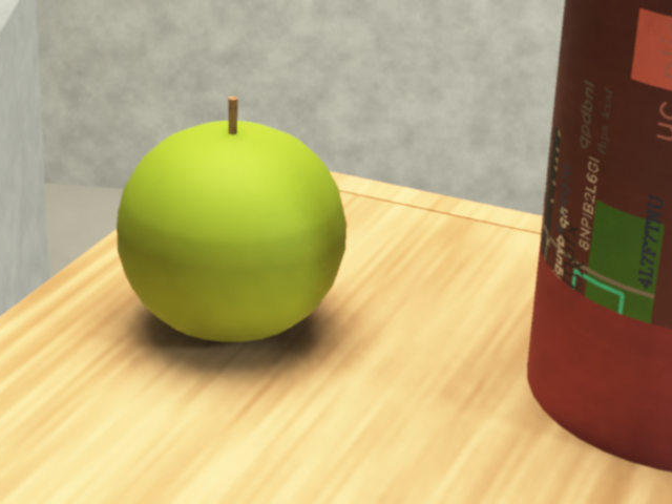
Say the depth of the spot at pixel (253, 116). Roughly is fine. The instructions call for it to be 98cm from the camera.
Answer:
The depth is 339cm.
